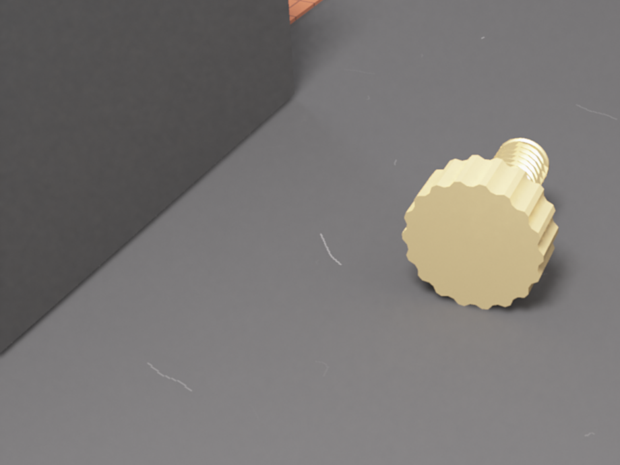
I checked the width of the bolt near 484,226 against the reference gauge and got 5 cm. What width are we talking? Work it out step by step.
True size: about 5.0 cm (given)
So the width is 5.0 cm.
